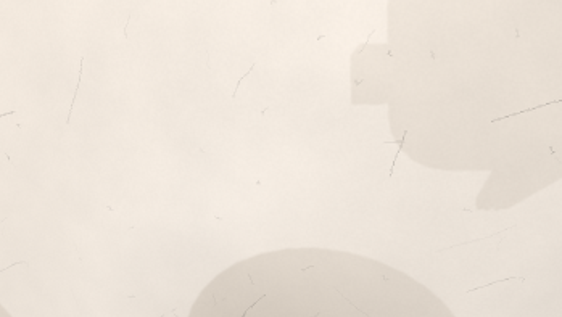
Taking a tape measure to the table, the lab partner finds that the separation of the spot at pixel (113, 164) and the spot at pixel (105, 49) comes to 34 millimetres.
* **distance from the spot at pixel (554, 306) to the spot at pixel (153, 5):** 141 millimetres.
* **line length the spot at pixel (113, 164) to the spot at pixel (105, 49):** 34 millimetres.
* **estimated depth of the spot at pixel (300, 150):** 151 millimetres.
